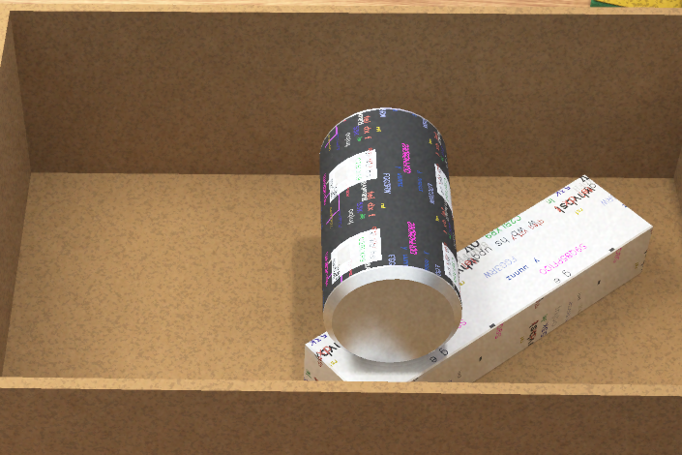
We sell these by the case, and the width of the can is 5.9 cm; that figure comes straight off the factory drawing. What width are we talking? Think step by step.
True size = 5.9 cm (as stated)
There's nothing to calculate: the width is 5.9 cm.
